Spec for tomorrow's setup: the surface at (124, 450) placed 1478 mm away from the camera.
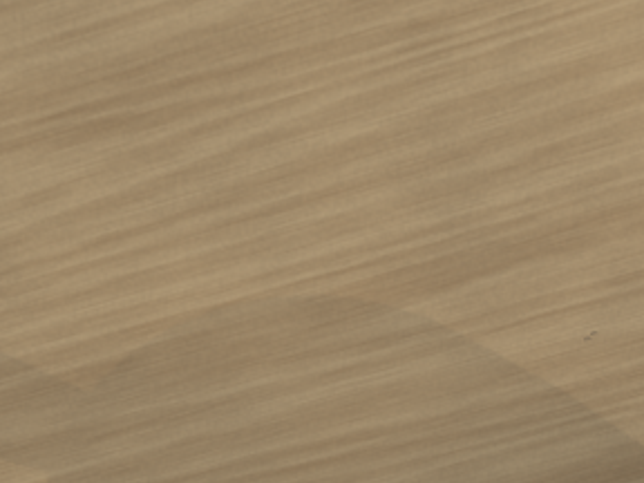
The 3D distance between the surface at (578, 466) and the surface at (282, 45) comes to 81 mm.
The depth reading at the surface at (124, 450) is 144 mm.
